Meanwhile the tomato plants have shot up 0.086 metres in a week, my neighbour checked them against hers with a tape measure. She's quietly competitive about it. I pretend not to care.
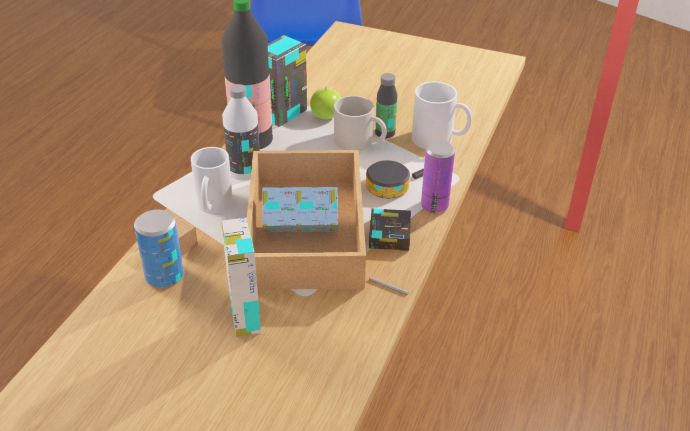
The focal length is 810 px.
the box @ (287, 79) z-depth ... 1.7 metres
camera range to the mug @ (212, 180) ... 1.5 metres
